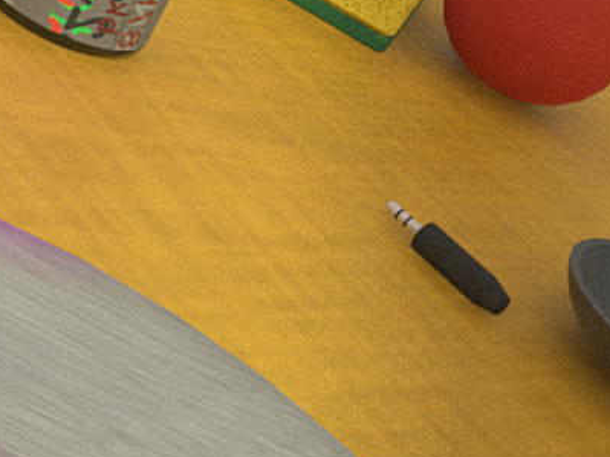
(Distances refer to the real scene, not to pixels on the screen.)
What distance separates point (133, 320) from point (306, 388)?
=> 57 millimeters.
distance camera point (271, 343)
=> 389 millimeters.
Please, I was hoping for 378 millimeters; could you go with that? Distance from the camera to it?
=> 389 millimeters.
